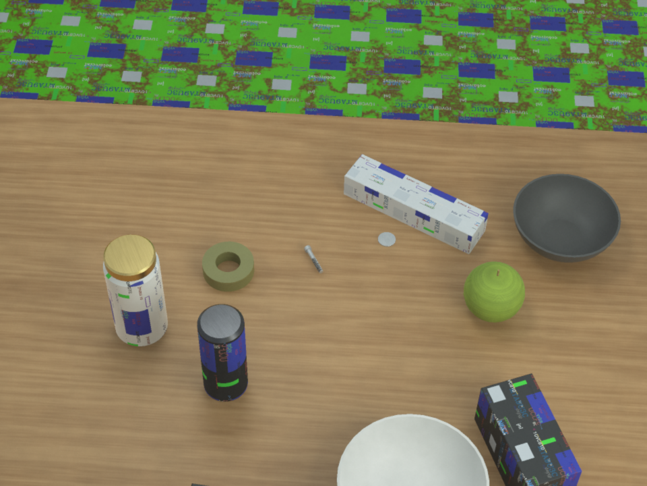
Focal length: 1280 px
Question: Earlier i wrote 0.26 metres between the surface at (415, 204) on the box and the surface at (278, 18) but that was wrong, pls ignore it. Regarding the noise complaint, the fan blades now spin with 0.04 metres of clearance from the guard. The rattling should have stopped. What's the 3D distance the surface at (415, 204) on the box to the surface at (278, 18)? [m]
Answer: 1.27 metres

